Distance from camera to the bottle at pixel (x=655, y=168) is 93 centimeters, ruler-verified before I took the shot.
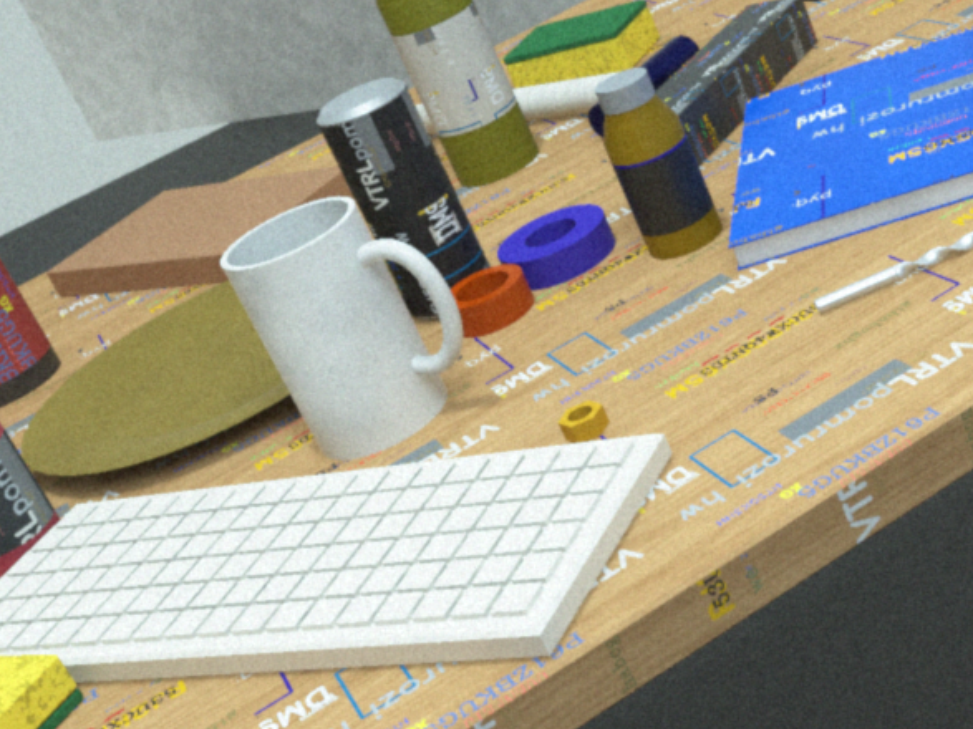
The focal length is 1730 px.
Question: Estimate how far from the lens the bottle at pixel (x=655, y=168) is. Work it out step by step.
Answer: Distance from the camera = 93.0 cm (as stated)
No estimate is needed, so the answer is 93.0 cm.
